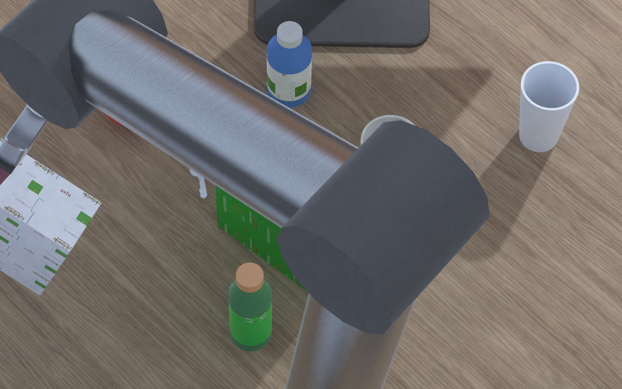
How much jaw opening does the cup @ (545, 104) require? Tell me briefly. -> 6 cm, roughly.
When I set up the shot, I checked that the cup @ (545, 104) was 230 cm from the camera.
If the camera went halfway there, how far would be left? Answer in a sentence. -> That would be 115 cm.
